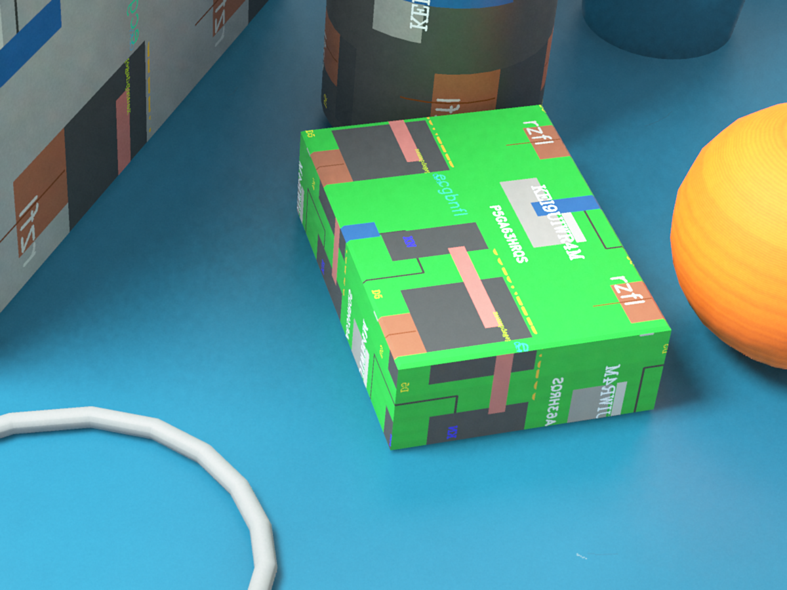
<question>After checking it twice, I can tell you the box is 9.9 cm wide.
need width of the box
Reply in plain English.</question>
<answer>The box measures 9.9 cm across.</answer>
